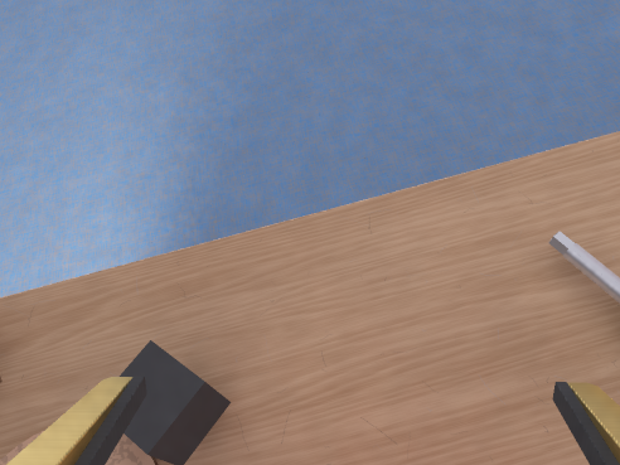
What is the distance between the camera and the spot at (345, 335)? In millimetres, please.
271 millimetres

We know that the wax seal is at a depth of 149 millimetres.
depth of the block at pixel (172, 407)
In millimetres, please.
232 millimetres

